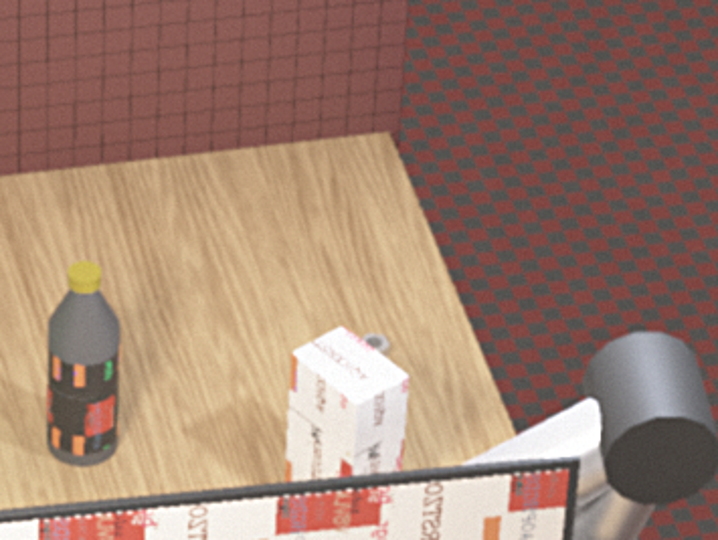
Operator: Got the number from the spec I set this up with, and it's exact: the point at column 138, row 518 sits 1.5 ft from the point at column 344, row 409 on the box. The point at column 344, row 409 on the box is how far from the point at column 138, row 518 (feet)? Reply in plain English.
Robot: Going straight from the point at column 344, row 409 on the box to the point at column 138, row 518 covers 1.5 ft.
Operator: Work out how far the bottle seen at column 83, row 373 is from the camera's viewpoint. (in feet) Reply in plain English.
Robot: In camera coordinates, the bottle seen at column 83, row 373 has a depth of 10.3 ft.
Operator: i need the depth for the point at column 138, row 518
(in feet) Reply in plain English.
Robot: The camera is separated from the point at column 138, row 518 by 8.7 ft.
